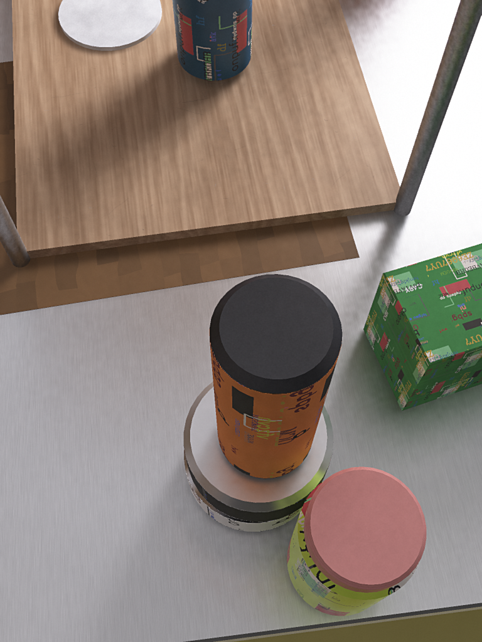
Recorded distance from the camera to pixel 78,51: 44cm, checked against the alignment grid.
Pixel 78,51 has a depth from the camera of 44cm.
